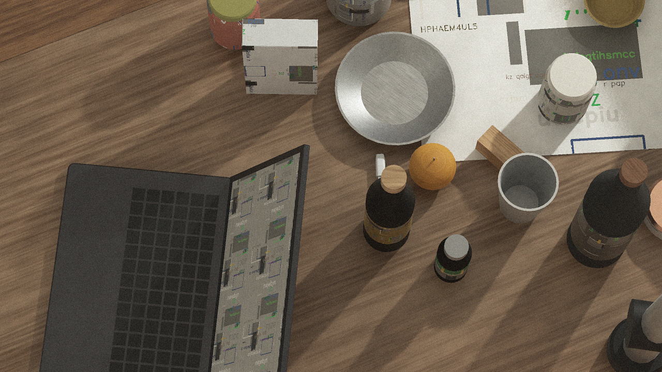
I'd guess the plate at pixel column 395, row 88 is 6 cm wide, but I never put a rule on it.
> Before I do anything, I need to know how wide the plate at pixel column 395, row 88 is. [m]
0.16 m
